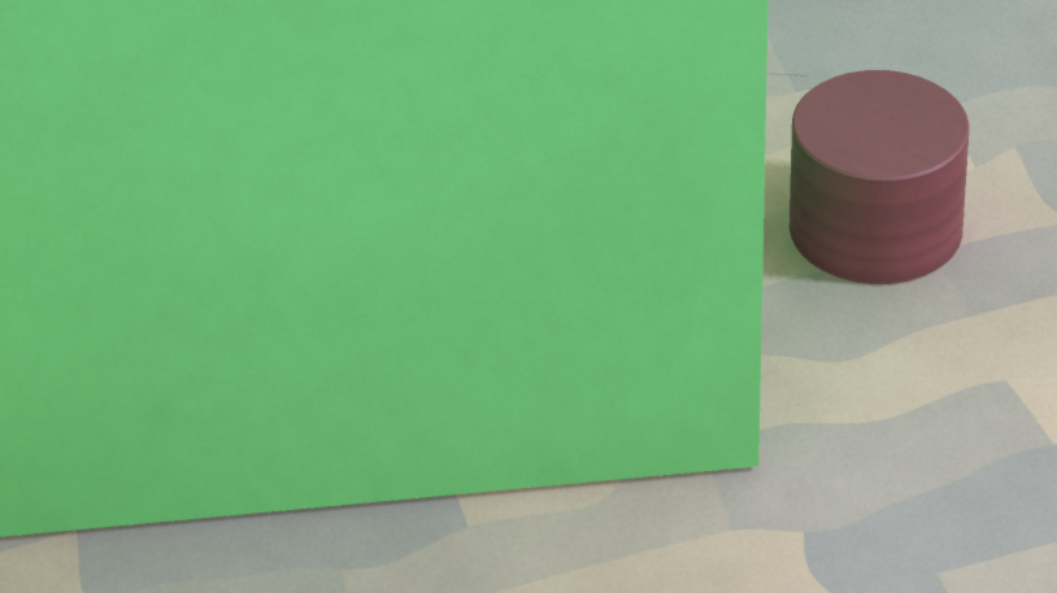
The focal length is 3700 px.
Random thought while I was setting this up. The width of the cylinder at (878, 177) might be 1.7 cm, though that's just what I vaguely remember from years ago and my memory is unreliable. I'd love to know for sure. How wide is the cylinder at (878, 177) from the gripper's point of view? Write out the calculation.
Depth ≈ 68.4 cm
Endpoints: (792, 172), (965, 181)
Apparent size = √((965 - 792)² + (181 - 172)²) = 173 px
Physical size = depth × apparent size / focal length = 68.4 × 173 / 3700 = 3.2 cm
